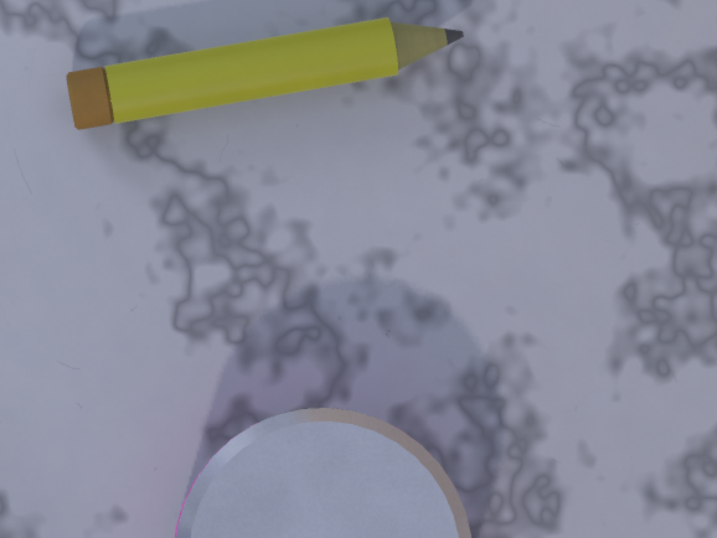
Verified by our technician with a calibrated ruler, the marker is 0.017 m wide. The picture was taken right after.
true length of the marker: 0.117 m
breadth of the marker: 0.017 m
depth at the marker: 0.999 m
